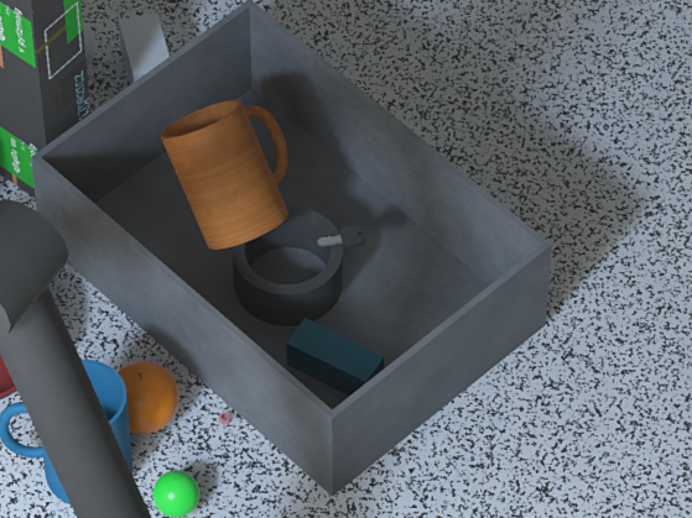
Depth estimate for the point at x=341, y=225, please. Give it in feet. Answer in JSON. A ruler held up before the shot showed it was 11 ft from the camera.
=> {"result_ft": 11}
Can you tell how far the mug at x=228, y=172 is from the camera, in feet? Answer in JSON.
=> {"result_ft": 11}
